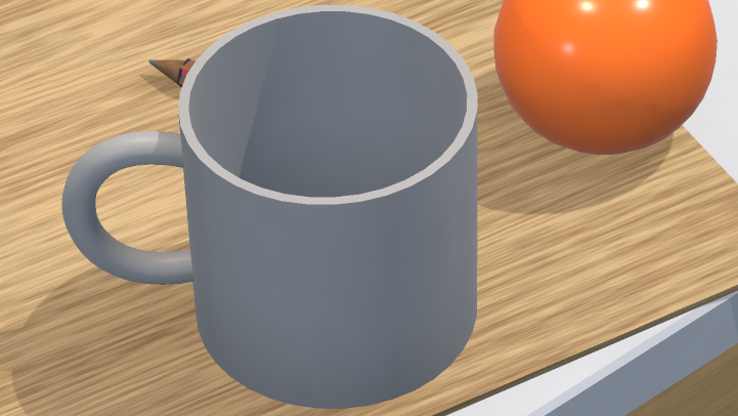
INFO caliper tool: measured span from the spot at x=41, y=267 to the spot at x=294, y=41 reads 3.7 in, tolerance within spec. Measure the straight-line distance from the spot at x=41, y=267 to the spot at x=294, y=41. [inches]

3.7 in

